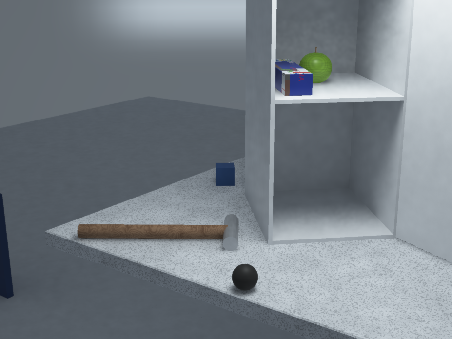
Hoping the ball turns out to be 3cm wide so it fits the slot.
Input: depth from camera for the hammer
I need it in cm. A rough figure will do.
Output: 119
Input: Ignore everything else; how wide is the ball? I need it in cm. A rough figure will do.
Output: 4
